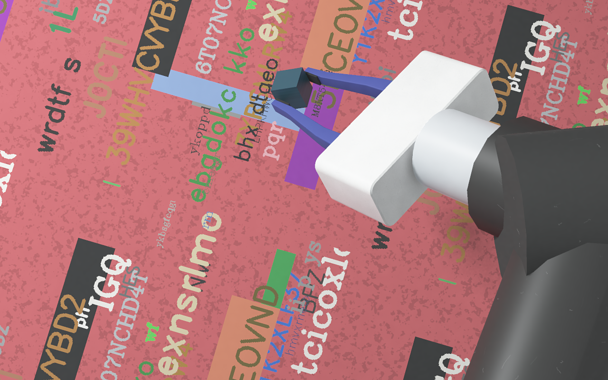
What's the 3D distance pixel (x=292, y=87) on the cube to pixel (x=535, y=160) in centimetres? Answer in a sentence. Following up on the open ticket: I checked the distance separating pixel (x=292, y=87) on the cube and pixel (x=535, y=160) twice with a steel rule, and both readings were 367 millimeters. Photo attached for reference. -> As the crow flies, pixel (x=292, y=87) on the cube to pixel (x=535, y=160) is 36.7 cm.
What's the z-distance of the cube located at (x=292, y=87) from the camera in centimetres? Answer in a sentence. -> The cube located at (x=292, y=87) is at a depth of 113.3 cm.
